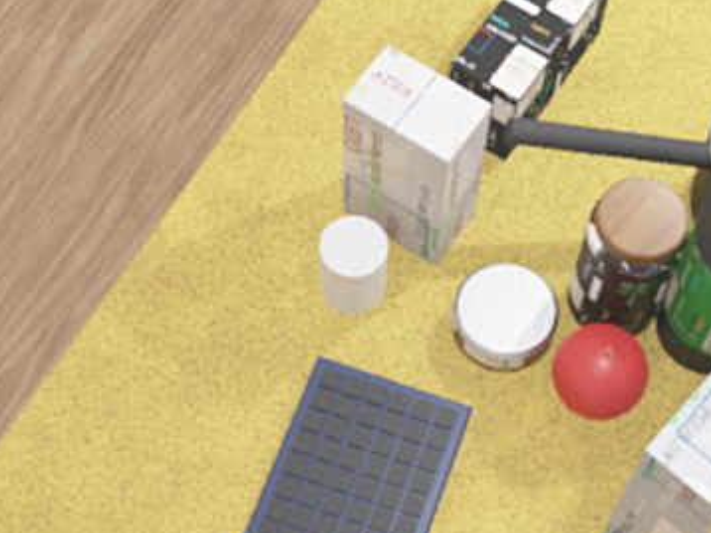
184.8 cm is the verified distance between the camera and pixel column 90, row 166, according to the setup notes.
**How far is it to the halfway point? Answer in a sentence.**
That comes to 92.4 cm.

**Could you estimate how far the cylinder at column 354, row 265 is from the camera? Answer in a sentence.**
The depth of the cylinder at column 354, row 265 is 96.8 cm.

